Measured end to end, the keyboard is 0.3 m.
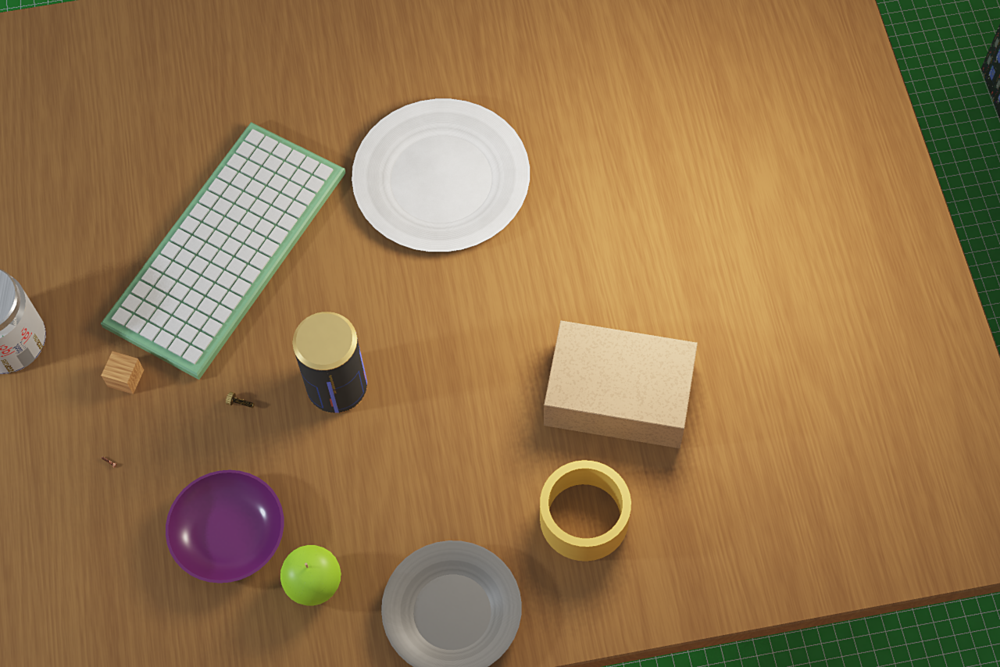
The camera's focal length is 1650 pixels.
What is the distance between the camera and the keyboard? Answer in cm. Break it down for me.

Actual size = 30.0 cm (from the question)
Opposite edges: (149, 352), (296, 144)
Size in the image = sqrt((296 - 149)^2 + (352 - 144)^2) = 255 px
Distance from the camera = focal length * actual size / size in the image = 1650 * 30.0 / 255 = 194.1 cm
